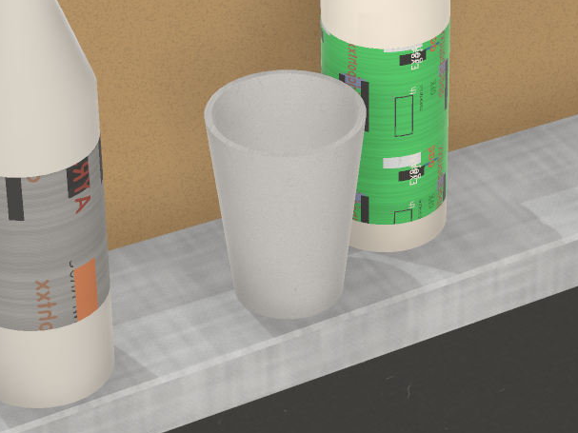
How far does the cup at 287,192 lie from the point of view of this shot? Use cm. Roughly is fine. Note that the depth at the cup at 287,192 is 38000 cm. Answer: About 116 cm, going by the photo. Is 38000 cm a typo?
